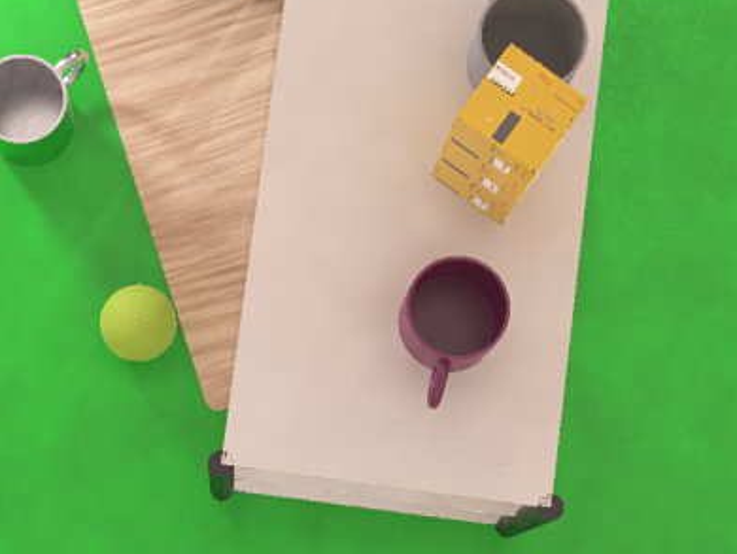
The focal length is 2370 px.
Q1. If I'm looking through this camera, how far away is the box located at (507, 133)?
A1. around 5.7 feet

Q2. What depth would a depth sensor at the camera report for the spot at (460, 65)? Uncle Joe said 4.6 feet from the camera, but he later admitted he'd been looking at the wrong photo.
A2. around 6.4 feet

